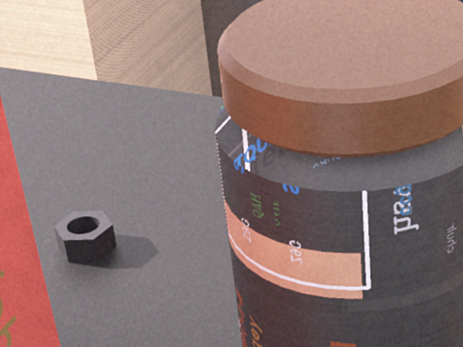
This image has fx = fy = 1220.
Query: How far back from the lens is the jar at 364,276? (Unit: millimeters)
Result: Seen from the camera, the jar at 364,276 lies at a depth of 253 mm.
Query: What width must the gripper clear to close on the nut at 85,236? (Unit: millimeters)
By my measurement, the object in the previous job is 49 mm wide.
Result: The span of the nut at 85,236 from edge to edge is 20 mm.
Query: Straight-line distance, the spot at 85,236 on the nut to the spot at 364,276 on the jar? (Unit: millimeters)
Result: Measured in 3D, the distance from the spot at 85,236 on the nut to the spot at 364,276 on the jar is 222 mm.
